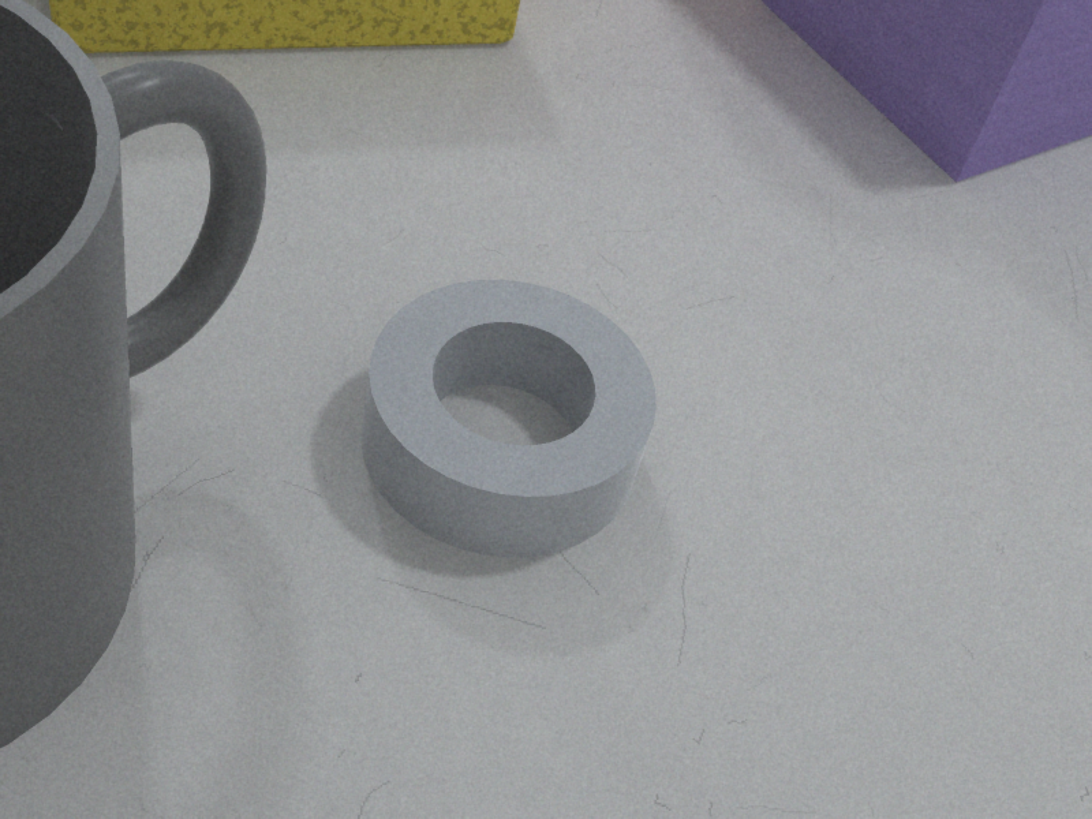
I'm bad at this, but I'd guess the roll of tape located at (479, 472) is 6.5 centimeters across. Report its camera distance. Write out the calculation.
True size ≈ 5.4 cm
Edge pixels: (366, 398), (647, 439)
Apparent size = sqrt((647 - 366)^2 + (439 - 398)^2) = 284 px
Focal length ≈ 1550 px
Depth = focal length * true size / apparent size = 1550 * 5.4 / 284 = 29.5 cm
